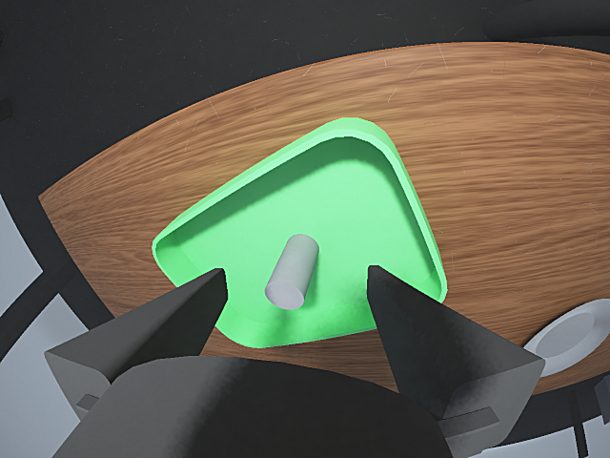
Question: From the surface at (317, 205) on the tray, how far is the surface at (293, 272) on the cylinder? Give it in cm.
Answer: Approximately 6 centimeters

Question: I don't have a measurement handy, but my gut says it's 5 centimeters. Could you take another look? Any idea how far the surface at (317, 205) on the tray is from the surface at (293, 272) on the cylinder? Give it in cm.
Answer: Approximately 6 centimeters

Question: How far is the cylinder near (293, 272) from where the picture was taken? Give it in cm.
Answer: Approximately 22 centimeters

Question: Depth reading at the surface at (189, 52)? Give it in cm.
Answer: Approximately 81 centimeters

